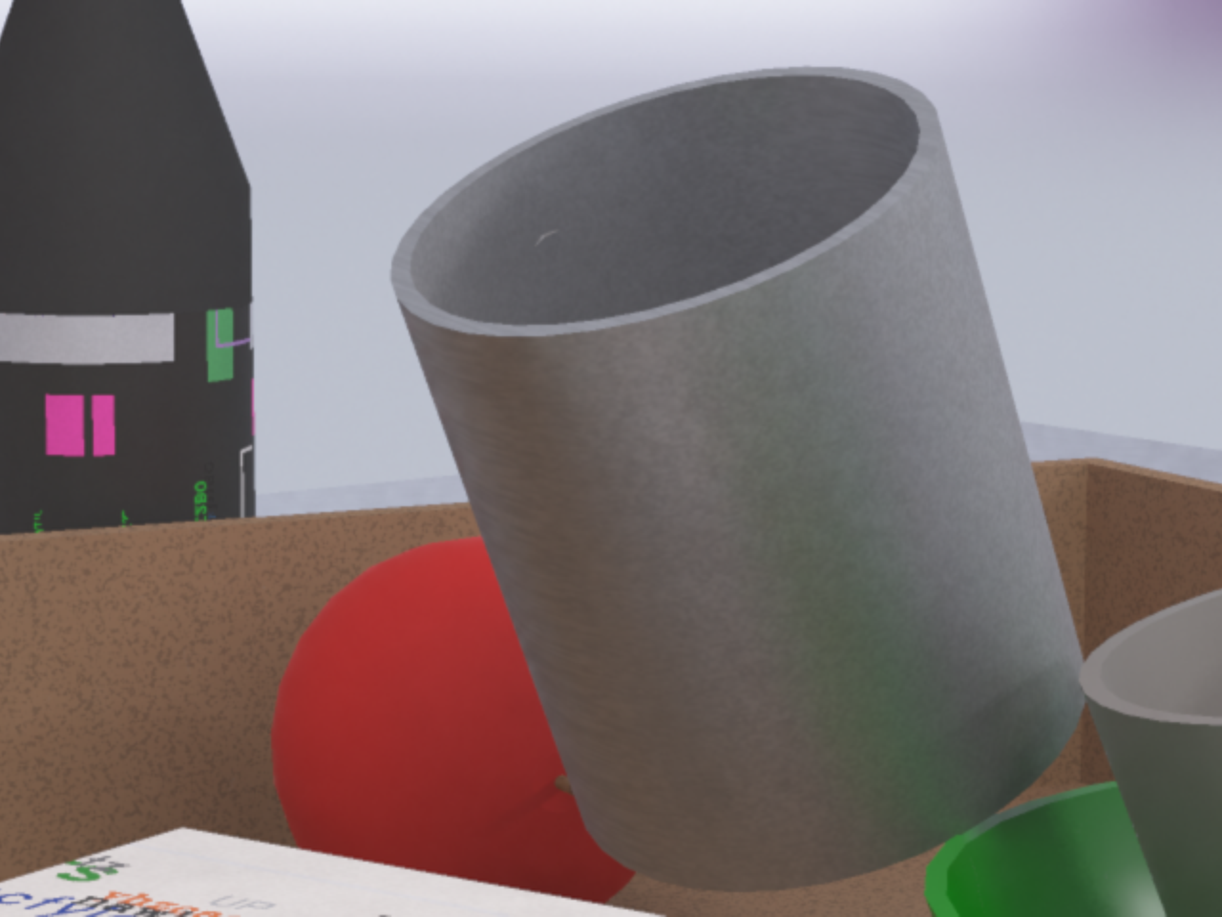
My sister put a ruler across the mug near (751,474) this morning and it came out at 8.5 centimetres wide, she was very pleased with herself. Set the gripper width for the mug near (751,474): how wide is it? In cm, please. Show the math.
Physical span ≈ 8.5 cm (as stated)
No estimate is needed, so the answer is 8.5 cm.
